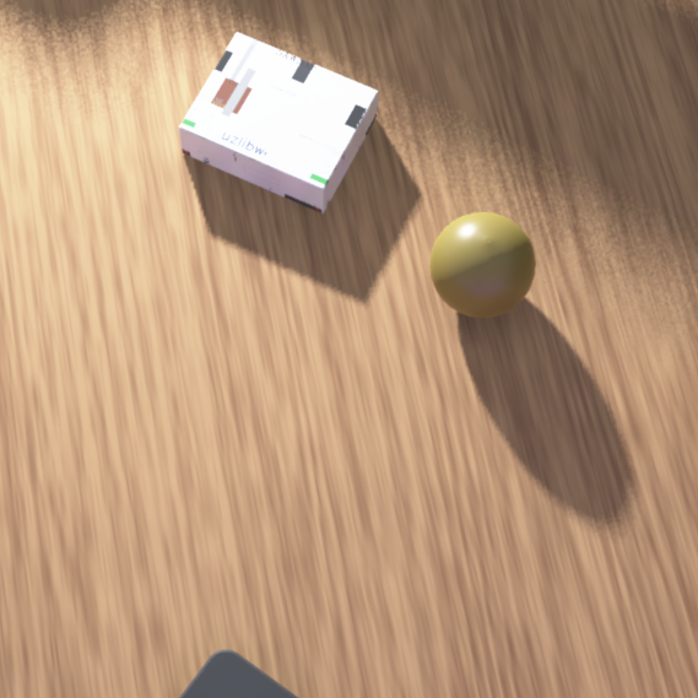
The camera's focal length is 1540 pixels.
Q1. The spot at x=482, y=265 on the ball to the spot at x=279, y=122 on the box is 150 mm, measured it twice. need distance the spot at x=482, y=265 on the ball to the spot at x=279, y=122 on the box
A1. 150 mm

